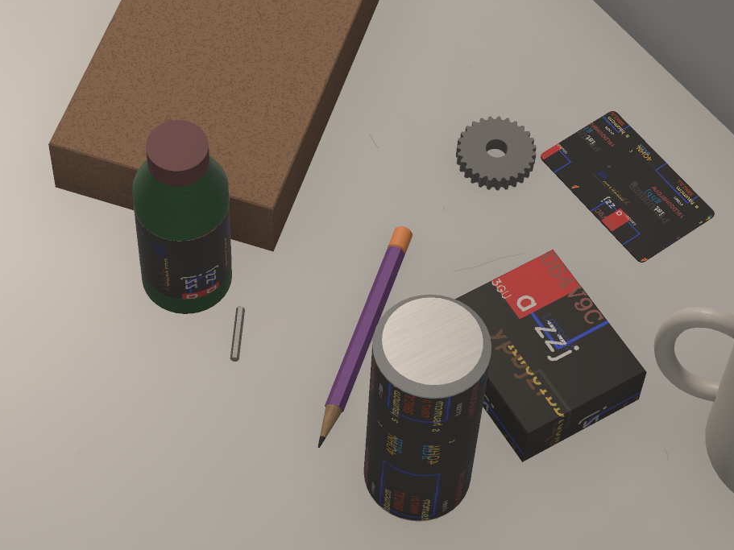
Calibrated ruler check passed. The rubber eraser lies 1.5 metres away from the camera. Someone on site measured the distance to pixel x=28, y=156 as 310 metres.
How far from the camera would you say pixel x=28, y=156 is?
That 310 metres doesn't fit this picture. I'd estimate 1.153 metres.
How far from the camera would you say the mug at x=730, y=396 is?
Approx. 1.017 metres.
